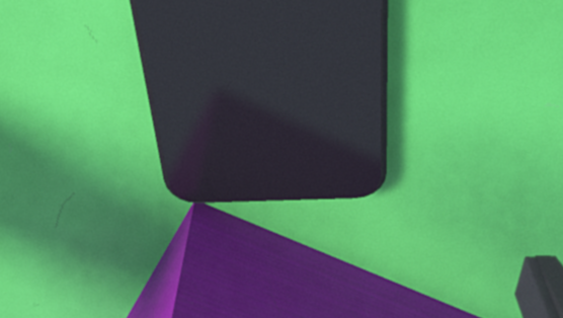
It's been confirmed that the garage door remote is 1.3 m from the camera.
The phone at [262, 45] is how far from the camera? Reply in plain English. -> Measured from the camera, the phone at [262, 45] is 0.219 m away.
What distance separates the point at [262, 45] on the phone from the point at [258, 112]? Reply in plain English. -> The direct distance between the point at [262, 45] on the phone and the point at [258, 112] works out to 0.022 m.
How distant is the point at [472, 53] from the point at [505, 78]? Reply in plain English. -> Between the point at [505, 78] and the point at [472, 53], the distance is 0.013 m.
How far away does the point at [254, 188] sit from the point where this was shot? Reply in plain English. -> The point at [254, 188] is at a depth of 0.248 m.
